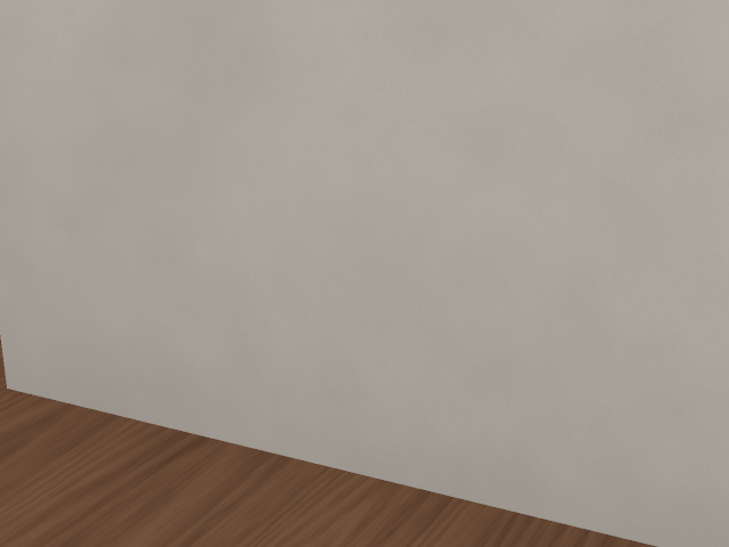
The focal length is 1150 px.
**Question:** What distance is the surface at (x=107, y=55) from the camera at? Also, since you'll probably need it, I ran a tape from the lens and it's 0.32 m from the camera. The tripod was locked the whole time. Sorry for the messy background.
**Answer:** You said it's 0.32 m.

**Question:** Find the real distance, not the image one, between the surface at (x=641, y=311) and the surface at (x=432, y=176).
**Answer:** It comes to 0.062 m.

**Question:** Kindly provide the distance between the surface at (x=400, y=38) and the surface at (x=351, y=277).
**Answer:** It comes to 0.067 m.

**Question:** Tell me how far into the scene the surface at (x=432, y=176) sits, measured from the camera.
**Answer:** 0.292 m.

